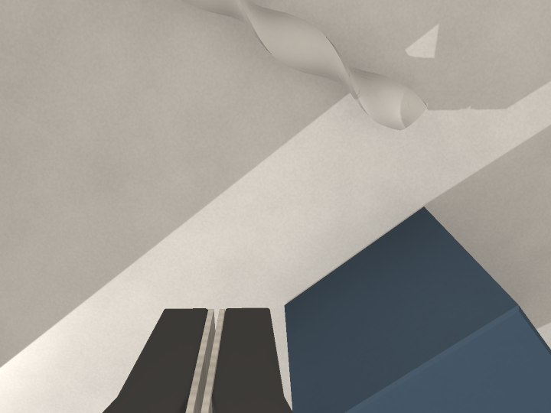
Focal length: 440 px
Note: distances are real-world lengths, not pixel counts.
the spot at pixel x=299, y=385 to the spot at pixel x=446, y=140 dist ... 77 millimetres.
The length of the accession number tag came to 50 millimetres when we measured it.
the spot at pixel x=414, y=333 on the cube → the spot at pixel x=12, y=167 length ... 115 millimetres.
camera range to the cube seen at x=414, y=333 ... 94 millimetres.
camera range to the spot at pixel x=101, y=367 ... 149 millimetres.
